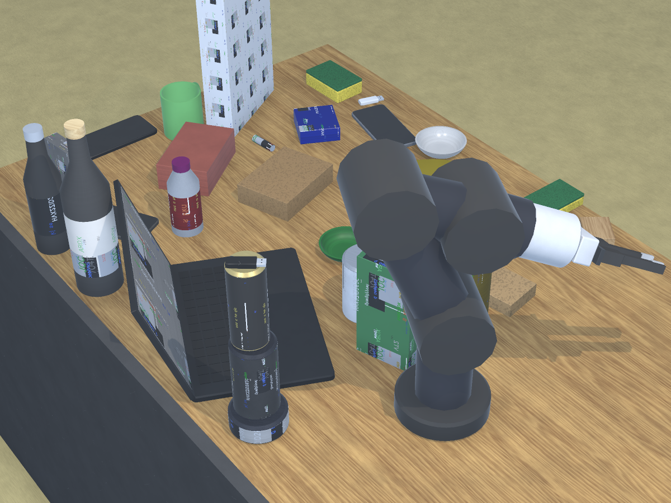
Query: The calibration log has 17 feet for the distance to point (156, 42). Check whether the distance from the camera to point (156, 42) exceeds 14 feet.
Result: yes
